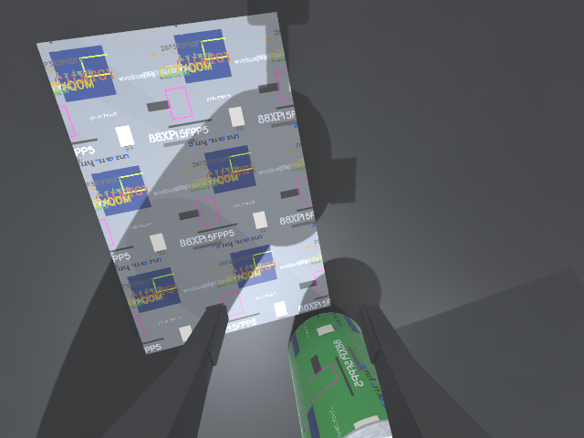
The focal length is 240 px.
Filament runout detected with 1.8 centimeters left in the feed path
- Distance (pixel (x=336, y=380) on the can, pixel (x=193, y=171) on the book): 17.4 centimeters
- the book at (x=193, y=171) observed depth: 17.9 centimeters
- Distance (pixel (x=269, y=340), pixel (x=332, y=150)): 18.2 centimeters
